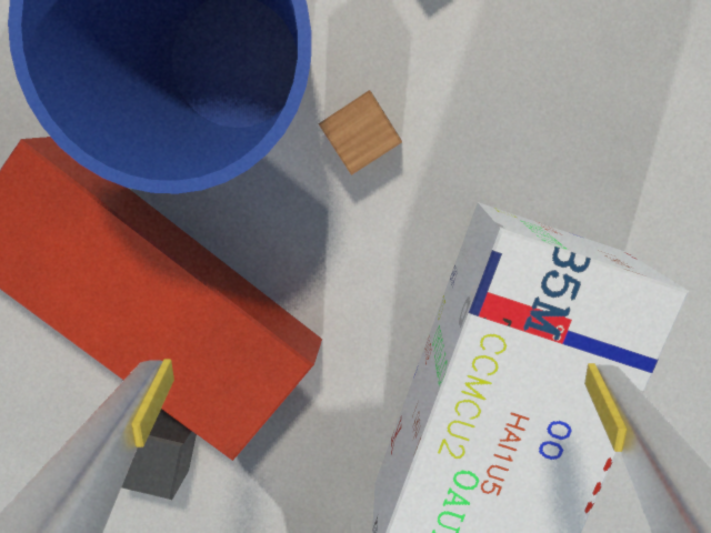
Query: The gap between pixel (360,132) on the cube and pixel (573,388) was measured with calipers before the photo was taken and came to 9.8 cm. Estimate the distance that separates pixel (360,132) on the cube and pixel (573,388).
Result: 9.8 cm
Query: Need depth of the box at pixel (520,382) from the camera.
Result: approximately 19.3 cm
